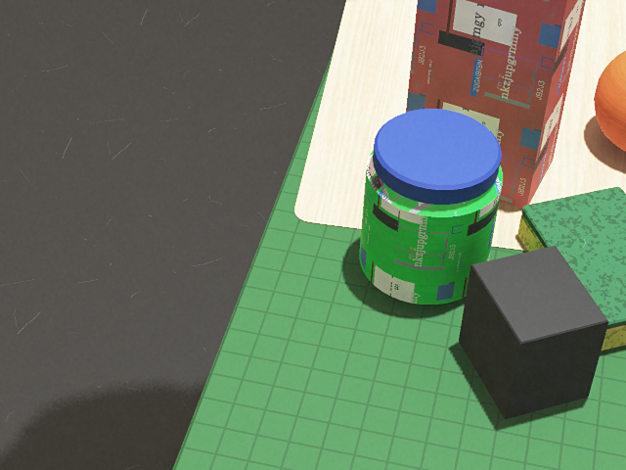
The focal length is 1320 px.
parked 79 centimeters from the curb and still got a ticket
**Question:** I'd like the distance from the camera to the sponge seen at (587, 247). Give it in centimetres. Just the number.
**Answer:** 83.3

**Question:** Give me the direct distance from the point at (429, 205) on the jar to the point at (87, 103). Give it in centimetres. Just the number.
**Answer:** 151.2

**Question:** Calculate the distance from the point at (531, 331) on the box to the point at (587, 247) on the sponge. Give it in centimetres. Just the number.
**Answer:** 12.9

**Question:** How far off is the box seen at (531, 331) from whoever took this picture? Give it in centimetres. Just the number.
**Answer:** 72.4

